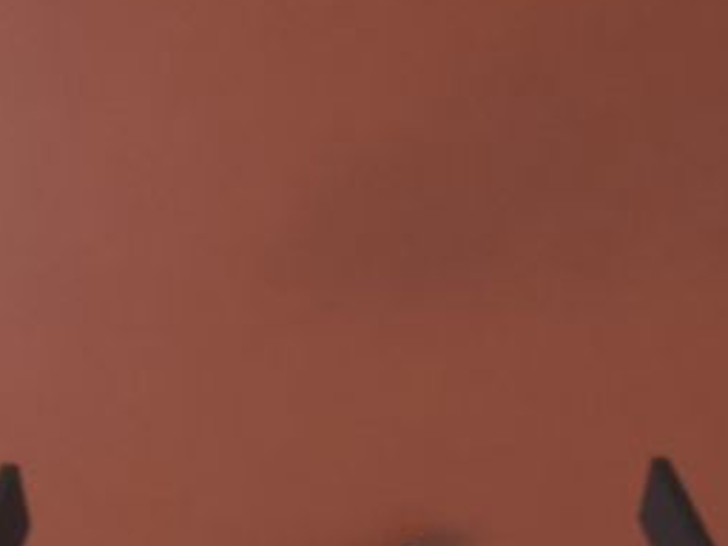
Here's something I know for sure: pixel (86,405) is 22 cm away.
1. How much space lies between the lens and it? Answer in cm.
22 cm
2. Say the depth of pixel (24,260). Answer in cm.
roughly 20.2 cm
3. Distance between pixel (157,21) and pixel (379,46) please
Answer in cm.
roughly 4.5 cm
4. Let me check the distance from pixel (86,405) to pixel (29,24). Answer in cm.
roughly 9.3 cm
